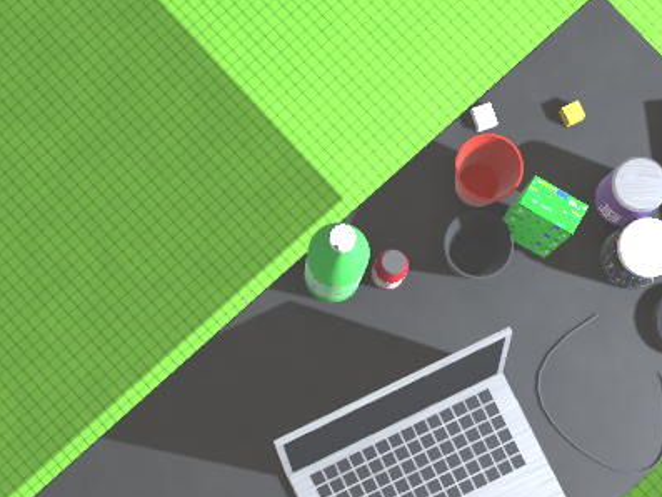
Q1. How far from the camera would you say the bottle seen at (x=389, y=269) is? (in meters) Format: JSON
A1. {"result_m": 1.96}

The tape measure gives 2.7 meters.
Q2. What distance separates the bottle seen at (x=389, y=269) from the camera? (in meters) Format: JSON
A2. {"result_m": 2.7}

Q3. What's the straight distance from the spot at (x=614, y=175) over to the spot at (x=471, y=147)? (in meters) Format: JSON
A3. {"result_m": 0.26}

